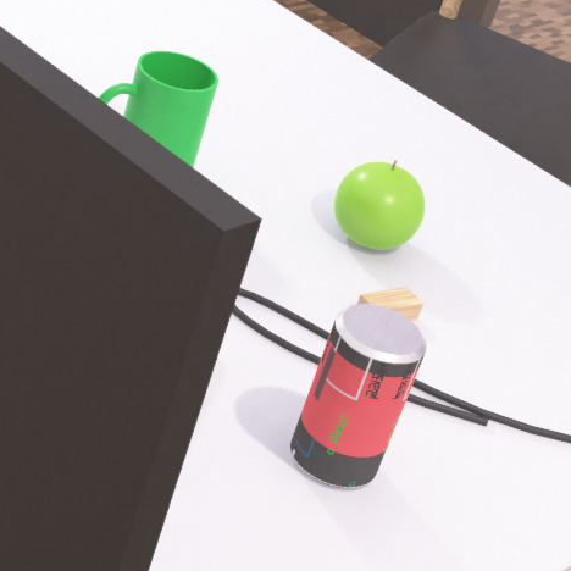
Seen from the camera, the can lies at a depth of 1110 millimeters.
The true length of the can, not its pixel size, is 134 millimeters.
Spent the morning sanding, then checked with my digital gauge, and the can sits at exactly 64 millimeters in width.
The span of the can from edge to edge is 64 millimeters.
